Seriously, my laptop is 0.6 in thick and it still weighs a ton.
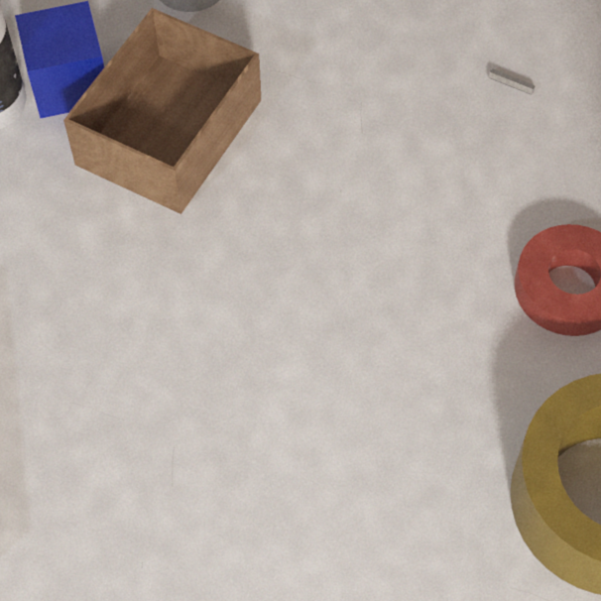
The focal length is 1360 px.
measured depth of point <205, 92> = 35.9 in
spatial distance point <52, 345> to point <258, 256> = 5.5 in
